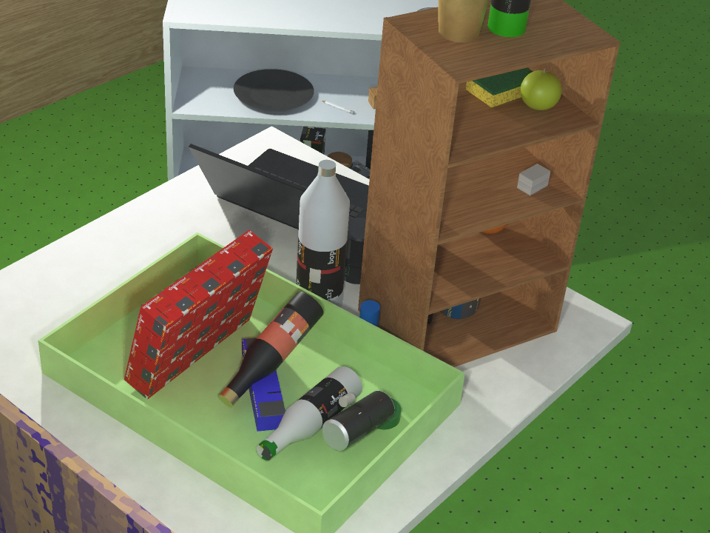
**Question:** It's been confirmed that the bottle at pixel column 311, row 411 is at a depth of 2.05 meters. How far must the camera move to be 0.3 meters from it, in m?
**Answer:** That comes to 1.75 meters.

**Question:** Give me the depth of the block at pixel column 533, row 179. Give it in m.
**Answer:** The camera is 2.14 meters from the block at pixel column 533, row 179.

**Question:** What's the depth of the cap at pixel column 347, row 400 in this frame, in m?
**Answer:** The depth is 2.08 meters.

